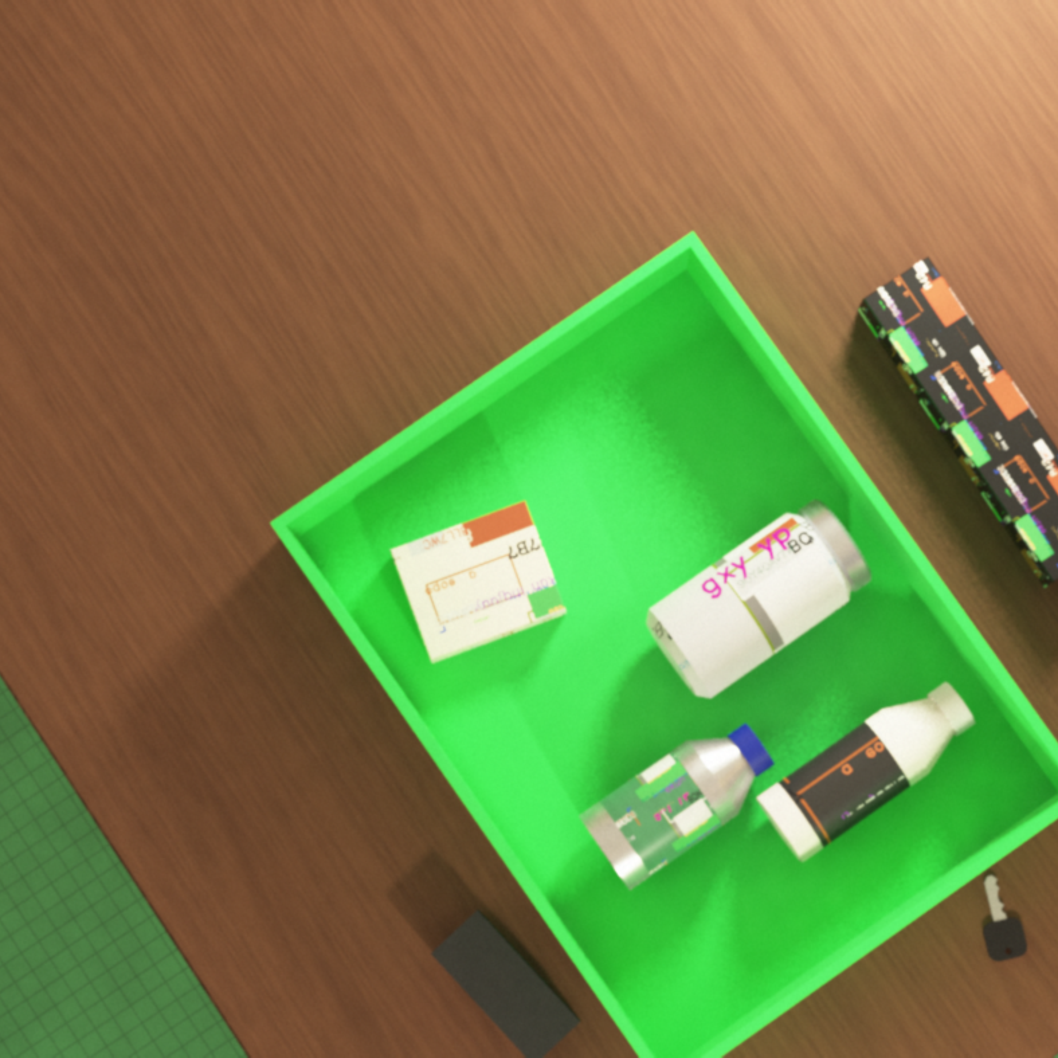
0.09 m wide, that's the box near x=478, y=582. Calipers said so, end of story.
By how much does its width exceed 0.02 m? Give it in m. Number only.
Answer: 0.07
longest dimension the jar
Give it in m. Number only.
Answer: 0.14
